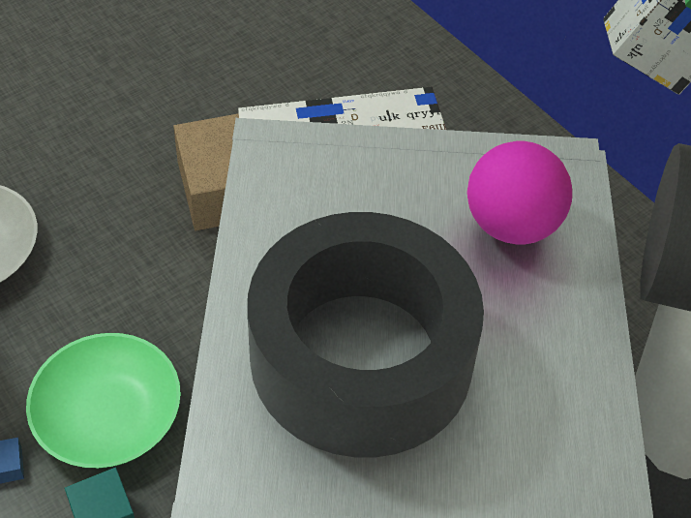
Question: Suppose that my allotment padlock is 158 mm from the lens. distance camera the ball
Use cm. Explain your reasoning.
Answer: True size ≈ 5.6 cm
Edges: (466, 192), (572, 192)
Size in the image = 572 − 466 = 106 px
Focal length ≈ 1150 px
Distance from the camera = focal length × true size ÷ size in the image = 1150 × 5.6 ÷ 106 = 60.8 cm
